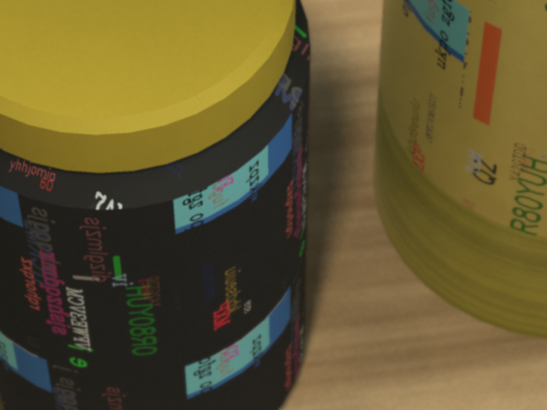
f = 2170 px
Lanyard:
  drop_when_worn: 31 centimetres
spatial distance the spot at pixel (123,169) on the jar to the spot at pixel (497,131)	9.2 centimetres
